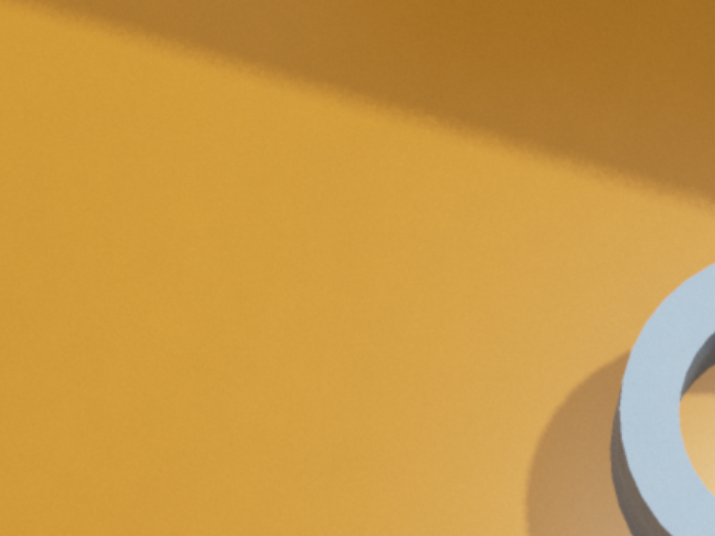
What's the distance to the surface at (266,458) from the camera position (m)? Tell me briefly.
1.012 m from the camera.
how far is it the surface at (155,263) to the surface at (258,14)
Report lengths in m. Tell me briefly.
0.097 m or so.
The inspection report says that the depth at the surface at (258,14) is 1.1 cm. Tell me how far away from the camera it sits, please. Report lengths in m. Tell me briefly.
1.1 cm can't be right. It looks like about 1.064 m.
